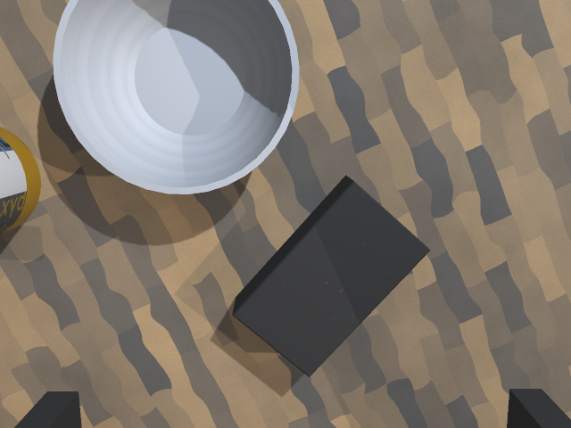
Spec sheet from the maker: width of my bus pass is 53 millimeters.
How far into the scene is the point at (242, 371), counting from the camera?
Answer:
about 271 millimeters
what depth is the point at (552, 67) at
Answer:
about 246 millimeters
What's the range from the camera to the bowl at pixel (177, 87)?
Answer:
about 239 millimeters
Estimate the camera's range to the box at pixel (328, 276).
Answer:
about 235 millimeters
